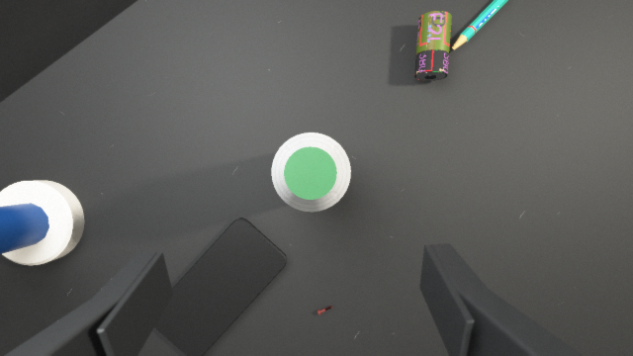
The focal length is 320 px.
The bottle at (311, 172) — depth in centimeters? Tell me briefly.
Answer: Roughly 17.9 centimeters.
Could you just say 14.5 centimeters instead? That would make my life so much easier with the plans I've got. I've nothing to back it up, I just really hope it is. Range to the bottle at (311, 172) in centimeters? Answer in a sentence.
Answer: That's 17.9 centimeters.
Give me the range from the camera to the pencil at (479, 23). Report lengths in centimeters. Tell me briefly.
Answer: 34.1 centimeters.
